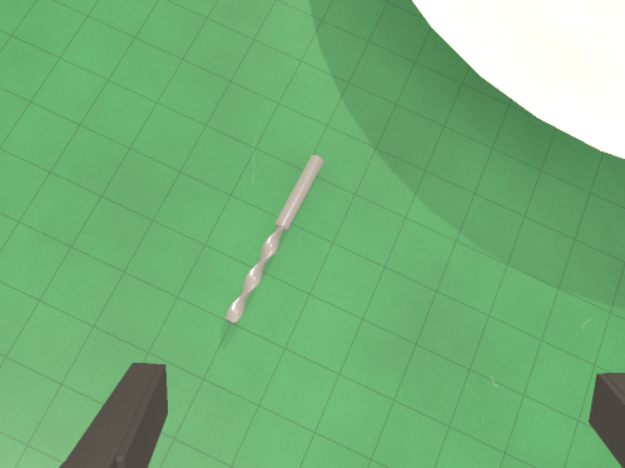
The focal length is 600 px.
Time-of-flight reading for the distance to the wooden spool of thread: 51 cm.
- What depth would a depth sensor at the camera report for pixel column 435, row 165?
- 21.6 cm
